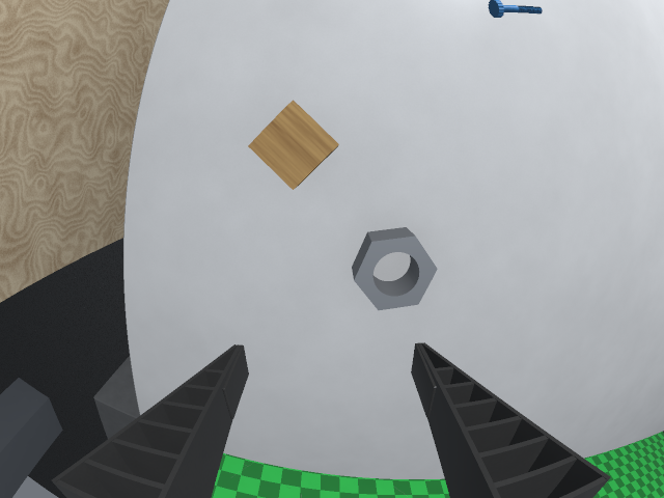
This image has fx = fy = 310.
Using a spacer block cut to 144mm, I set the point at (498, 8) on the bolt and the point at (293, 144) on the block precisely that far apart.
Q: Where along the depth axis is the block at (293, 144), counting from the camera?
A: 130mm
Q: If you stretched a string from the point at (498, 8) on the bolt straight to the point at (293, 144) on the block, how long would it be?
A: 144mm
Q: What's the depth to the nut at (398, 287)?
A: 168mm
